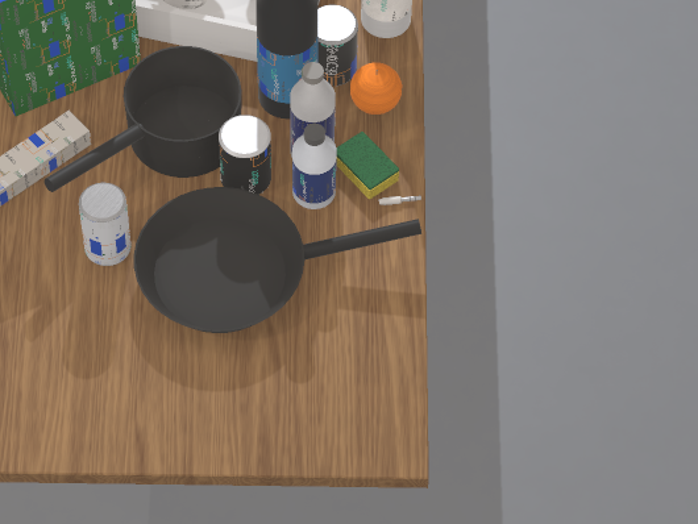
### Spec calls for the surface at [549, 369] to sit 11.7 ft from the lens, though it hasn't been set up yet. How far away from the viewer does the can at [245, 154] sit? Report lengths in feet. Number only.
11.7

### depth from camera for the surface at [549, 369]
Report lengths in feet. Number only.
14.1

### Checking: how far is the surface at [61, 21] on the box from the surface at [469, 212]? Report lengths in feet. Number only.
3.6

